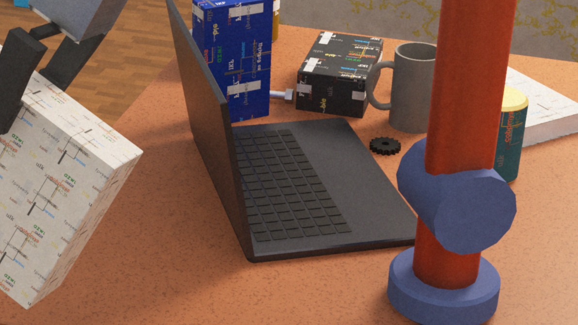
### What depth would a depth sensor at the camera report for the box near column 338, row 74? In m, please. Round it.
1.6 meters from the camera.

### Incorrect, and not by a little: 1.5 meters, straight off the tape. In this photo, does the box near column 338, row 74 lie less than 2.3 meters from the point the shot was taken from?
Yes

